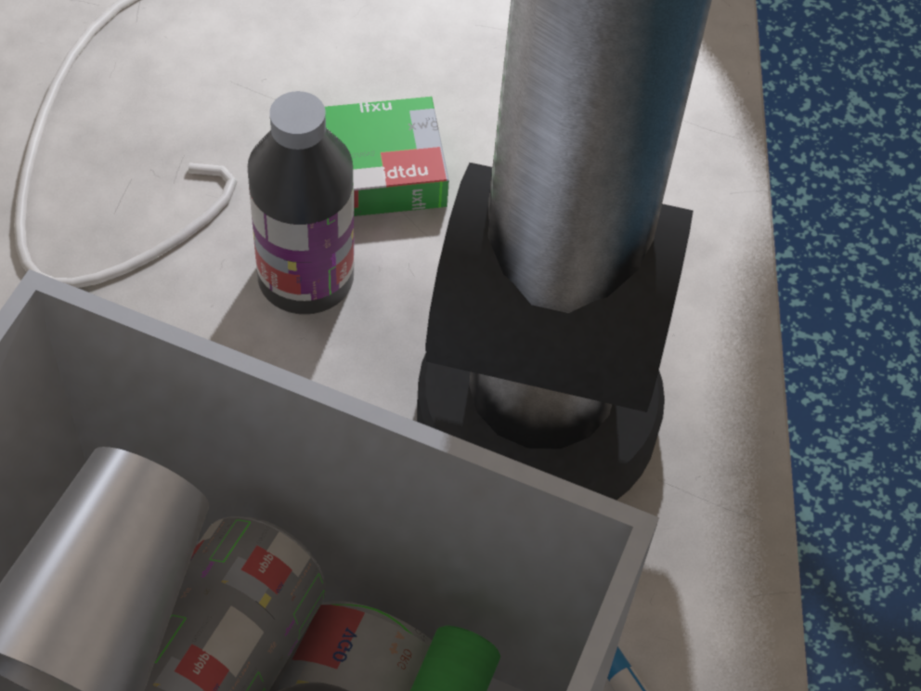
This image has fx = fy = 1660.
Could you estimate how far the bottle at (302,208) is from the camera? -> 0.913 m
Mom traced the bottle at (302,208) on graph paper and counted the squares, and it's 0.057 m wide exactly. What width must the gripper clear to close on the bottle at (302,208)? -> 0.057 m
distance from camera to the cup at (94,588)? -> 0.666 m
